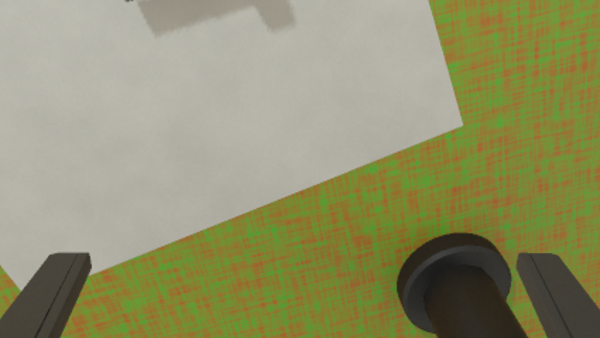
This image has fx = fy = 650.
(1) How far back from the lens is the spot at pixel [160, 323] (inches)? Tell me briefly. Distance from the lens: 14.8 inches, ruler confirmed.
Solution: Based on your figure, 14.8 inches.
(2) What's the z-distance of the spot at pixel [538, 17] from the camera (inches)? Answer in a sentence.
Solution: It's 12.4 inches away.
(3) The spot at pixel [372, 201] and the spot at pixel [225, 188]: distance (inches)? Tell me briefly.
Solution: Straight line: 3.1 inches.
